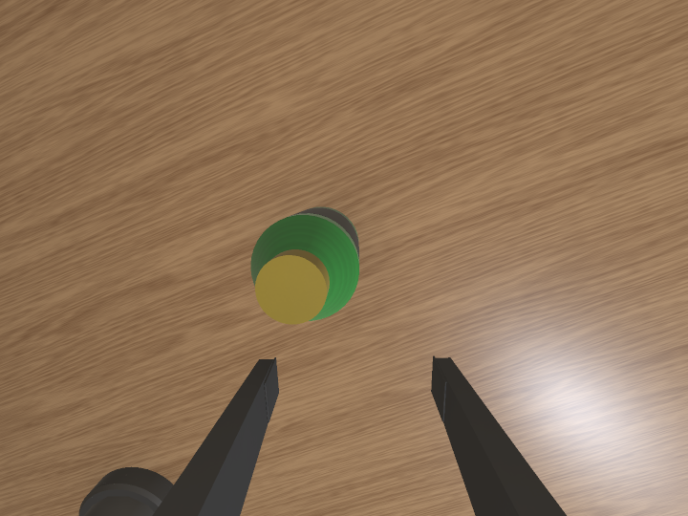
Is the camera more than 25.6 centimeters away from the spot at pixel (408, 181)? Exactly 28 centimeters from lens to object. yes
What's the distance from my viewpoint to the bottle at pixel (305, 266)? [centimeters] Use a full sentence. The camera is separated from the bottle at pixel (305, 266) by 15.6 centimeters.
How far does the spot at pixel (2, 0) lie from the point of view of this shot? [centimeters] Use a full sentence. Along the camera's viewing axis, the spot at pixel (2, 0) is 26.4 centimeters out.
